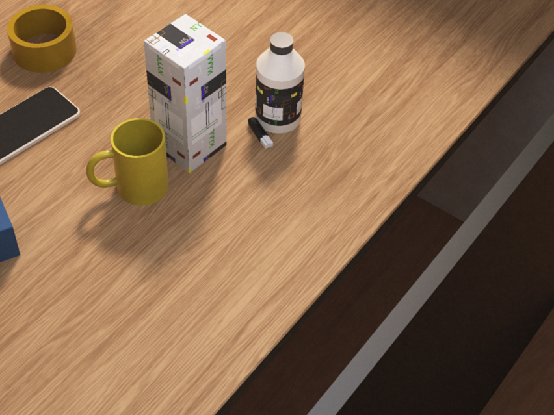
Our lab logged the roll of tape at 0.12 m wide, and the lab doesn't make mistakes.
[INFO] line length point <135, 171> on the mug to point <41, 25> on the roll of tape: 0.49 m
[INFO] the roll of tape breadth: 0.12 m
